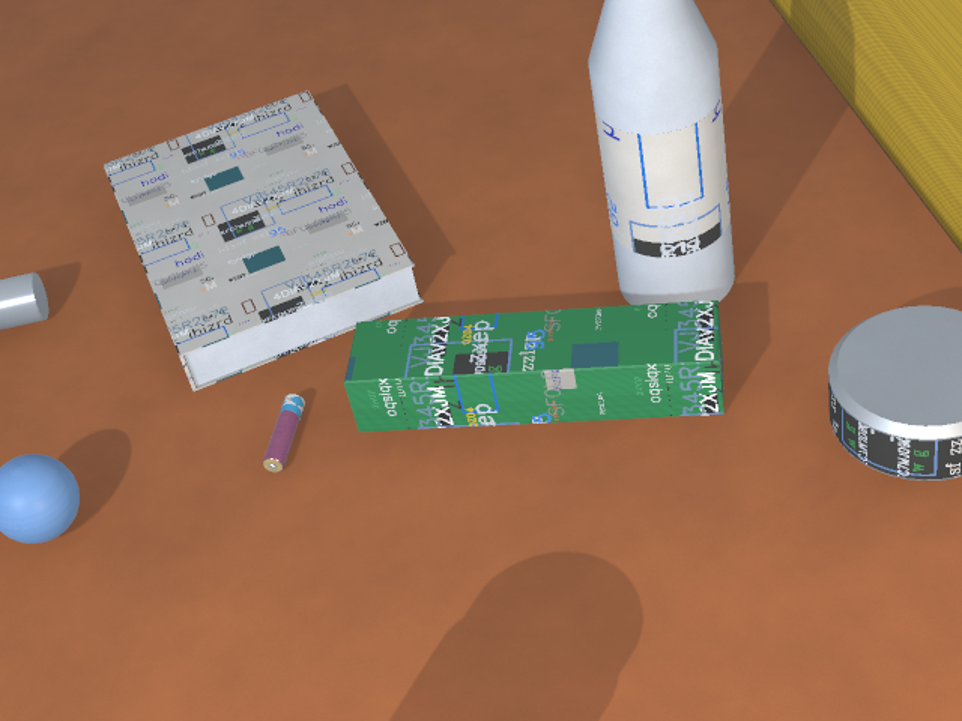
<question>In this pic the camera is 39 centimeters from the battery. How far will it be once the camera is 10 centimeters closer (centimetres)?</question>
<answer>That would be 29 centimeters.</answer>
